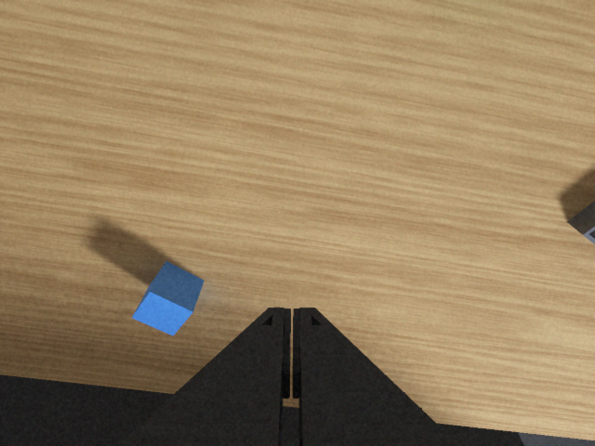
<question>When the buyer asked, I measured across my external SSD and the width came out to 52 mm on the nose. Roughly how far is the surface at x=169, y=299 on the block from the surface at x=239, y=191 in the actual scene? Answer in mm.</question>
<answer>Roughly 76 mm in a straight line.</answer>
